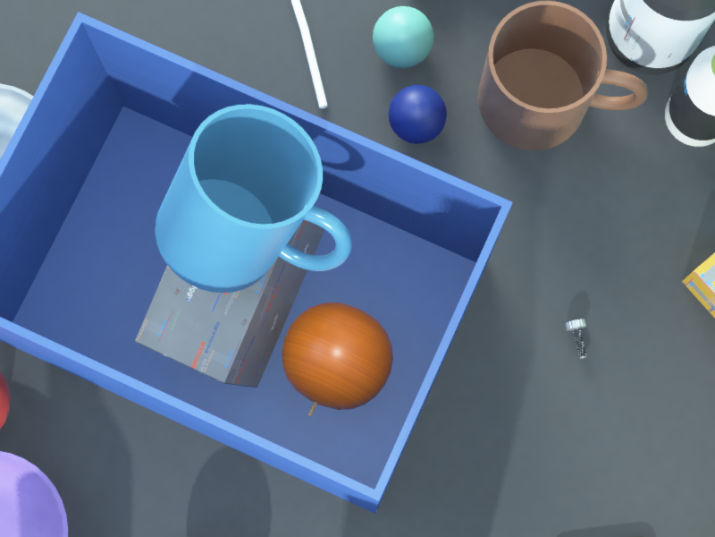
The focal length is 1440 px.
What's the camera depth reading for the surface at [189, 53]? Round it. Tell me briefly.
The surface at [189, 53] is at a depth of 109 cm.
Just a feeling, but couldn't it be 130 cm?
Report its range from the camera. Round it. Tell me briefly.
The surface at [189, 53] sits 109 cm from the camera.
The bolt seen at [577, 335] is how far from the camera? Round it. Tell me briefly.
In camera coordinates, the bolt seen at [577, 335] has a depth of 104 cm.
